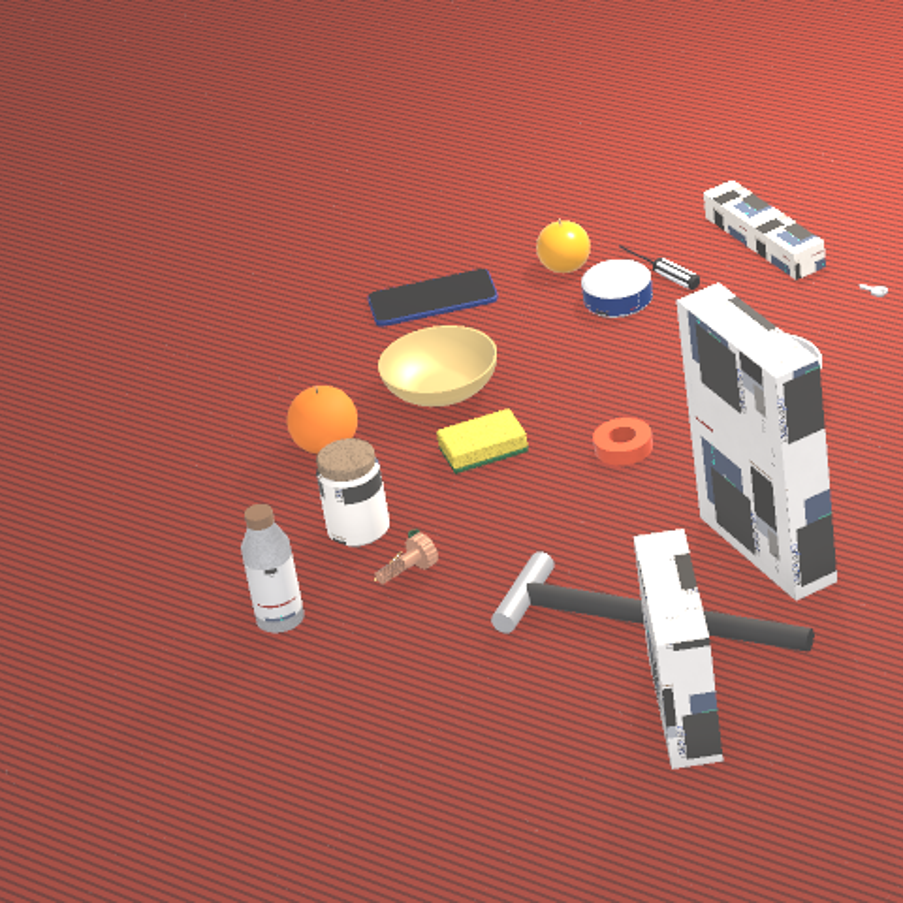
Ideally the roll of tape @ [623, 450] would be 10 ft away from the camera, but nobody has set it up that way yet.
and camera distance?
12 ft
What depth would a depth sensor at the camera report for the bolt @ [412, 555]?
12 ft
